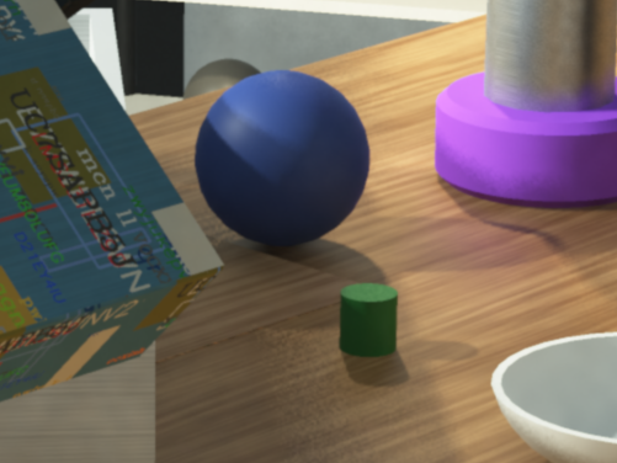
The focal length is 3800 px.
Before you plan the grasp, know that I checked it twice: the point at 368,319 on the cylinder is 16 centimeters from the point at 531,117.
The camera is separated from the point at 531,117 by 120 centimeters.
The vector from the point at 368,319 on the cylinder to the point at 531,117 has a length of 16 centimeters.
